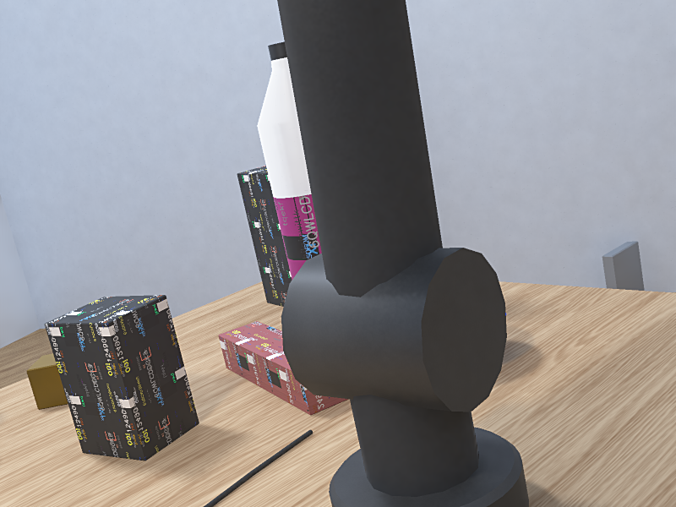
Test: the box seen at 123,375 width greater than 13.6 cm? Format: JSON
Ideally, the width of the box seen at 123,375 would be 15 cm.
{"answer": false}
